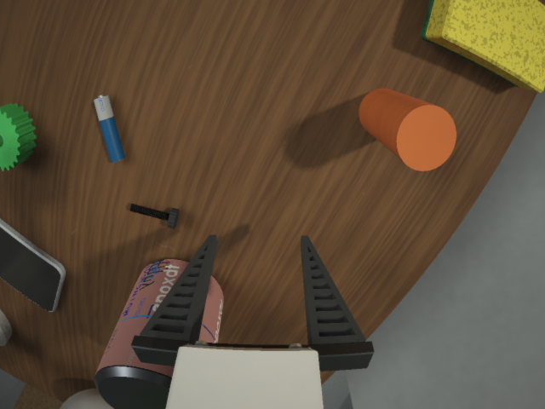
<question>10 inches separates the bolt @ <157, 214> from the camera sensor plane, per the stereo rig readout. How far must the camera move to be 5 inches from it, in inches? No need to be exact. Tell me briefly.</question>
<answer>It works out to 5 inches.</answer>
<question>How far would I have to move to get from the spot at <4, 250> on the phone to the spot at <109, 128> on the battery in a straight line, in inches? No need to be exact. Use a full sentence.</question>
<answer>Between the spot at <4, 250> on the phone and the spot at <109, 128> on the battery, the distance is 9 inches.</answer>
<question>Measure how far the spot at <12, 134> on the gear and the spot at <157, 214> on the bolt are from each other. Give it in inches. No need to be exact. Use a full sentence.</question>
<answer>A straight line from the spot at <12, 134> on the gear to the spot at <157, 214> on the bolt would be 6 inches long.</answer>
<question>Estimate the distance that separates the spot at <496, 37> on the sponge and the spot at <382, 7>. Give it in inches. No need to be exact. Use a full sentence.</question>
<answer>In the real scene, the spot at <496, 37> on the sponge and the spot at <382, 7> are separated by 3 inches, point to point.</answer>
